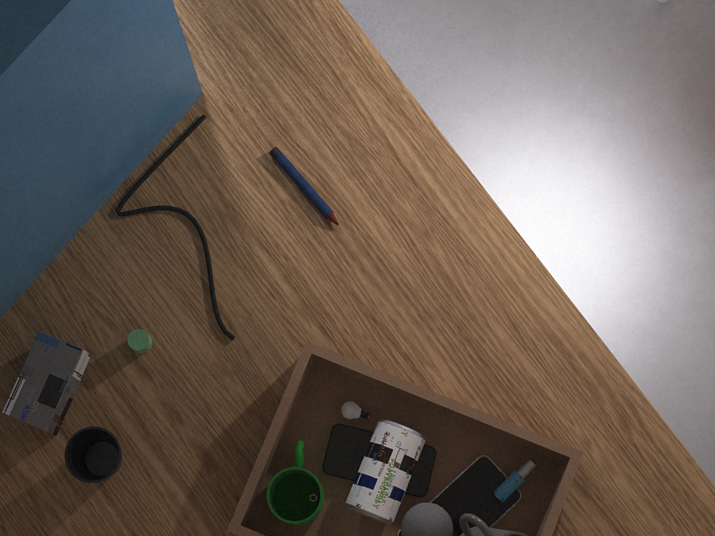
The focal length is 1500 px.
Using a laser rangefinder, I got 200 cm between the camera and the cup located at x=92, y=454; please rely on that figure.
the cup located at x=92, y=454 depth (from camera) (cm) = 200
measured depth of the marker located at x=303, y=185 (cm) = 206
